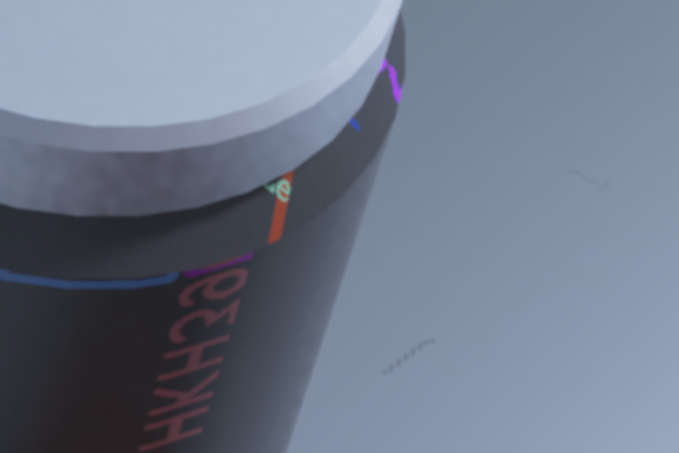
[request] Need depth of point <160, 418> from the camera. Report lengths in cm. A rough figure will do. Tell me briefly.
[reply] Depth: 42cm.
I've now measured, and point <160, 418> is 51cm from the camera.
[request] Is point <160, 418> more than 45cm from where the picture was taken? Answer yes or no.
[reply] Yes
